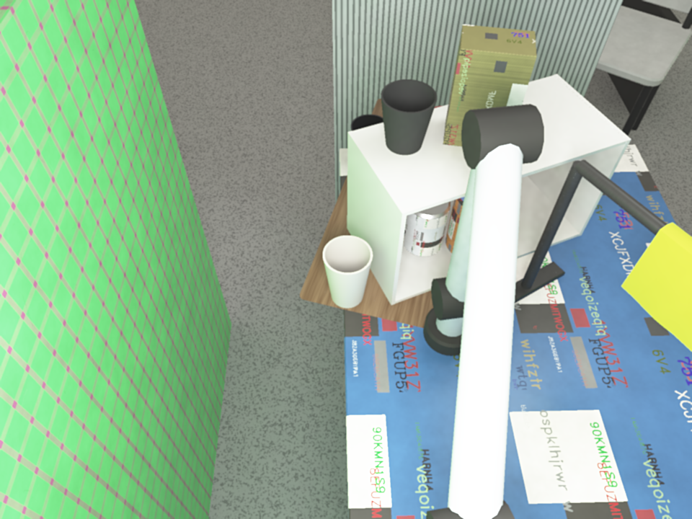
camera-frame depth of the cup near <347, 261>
94.8 centimetres

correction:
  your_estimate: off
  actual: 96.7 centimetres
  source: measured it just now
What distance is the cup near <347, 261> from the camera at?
96.7 centimetres

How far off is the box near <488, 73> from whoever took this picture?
77.5 centimetres

